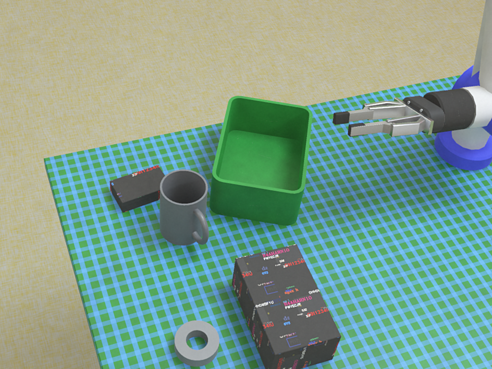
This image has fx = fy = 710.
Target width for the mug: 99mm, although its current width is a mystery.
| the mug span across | 71mm. |
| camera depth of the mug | 1097mm. |
